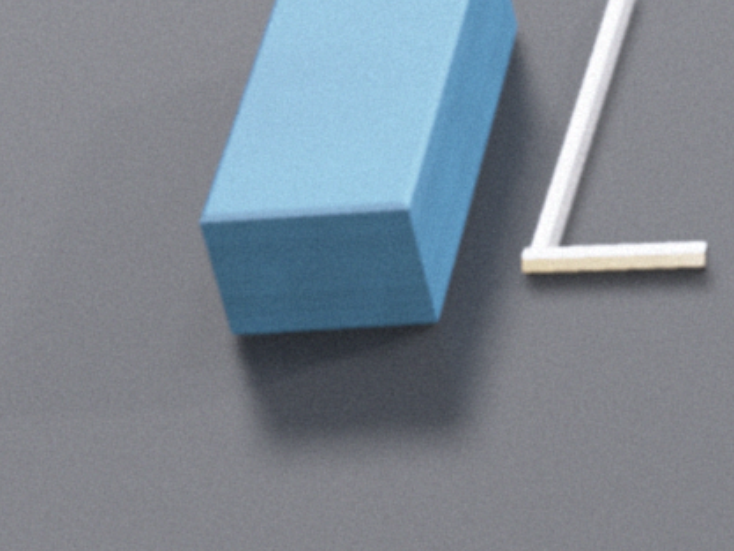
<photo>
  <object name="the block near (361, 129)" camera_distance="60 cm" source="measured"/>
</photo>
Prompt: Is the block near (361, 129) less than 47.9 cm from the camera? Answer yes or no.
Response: no

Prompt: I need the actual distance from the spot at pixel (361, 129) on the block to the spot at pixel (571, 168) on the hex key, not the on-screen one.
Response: 3 cm

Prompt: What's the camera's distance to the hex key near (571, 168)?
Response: 61.2 cm

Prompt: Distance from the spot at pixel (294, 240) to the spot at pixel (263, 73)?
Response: 3.3 cm

